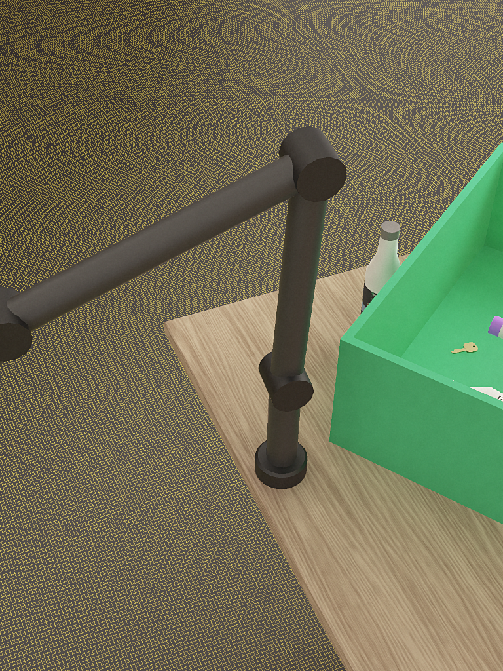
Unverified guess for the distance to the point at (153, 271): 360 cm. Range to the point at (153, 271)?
Approximately 314 cm.
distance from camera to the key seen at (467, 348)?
Approximately 168 cm.
